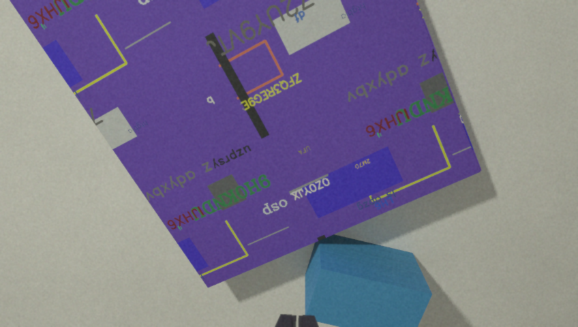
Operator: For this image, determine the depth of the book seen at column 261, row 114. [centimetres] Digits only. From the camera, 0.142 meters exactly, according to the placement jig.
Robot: 14.2
